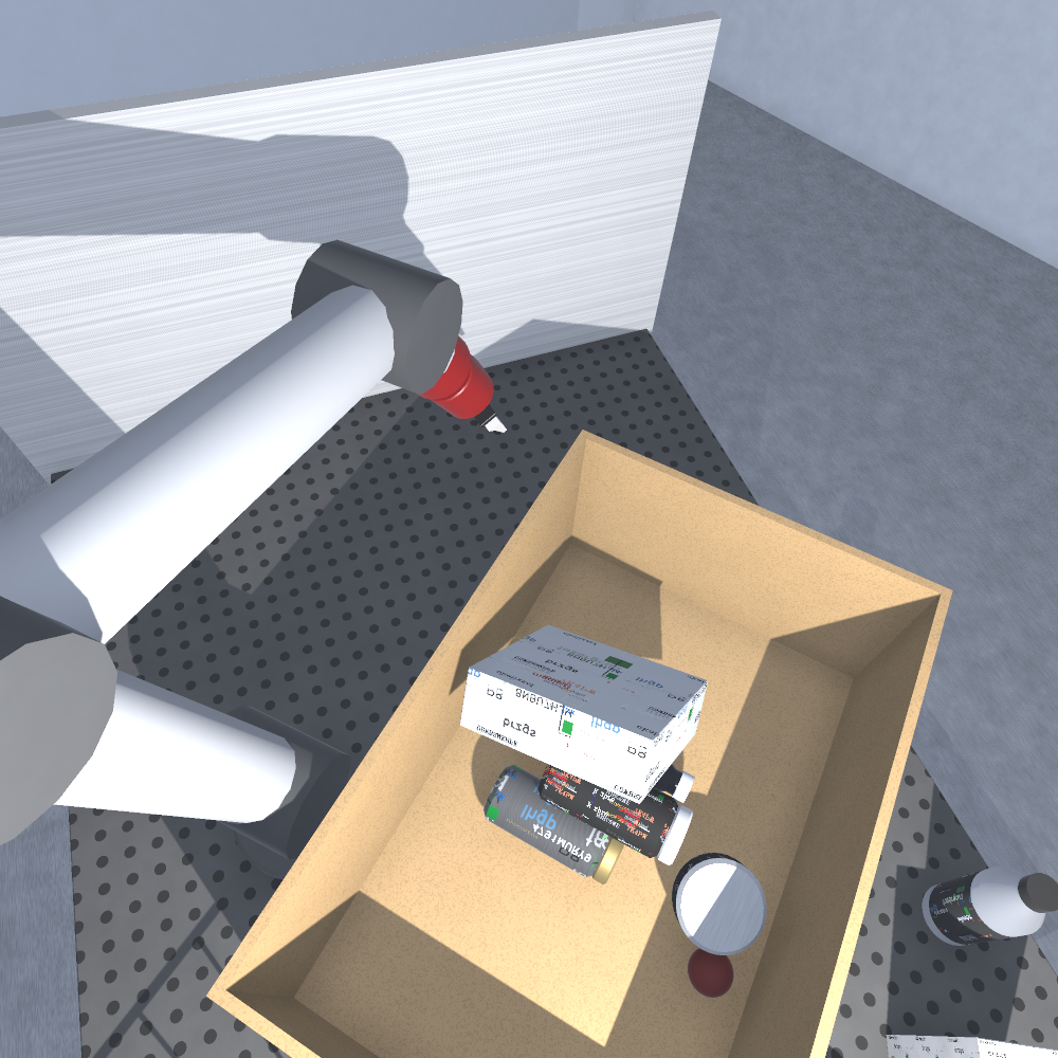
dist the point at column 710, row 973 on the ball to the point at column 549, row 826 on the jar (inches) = 7.7
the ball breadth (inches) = 1.6
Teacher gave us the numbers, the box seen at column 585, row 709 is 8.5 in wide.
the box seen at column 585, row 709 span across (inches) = 8.5
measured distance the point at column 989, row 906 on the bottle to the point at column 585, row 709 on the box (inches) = 16
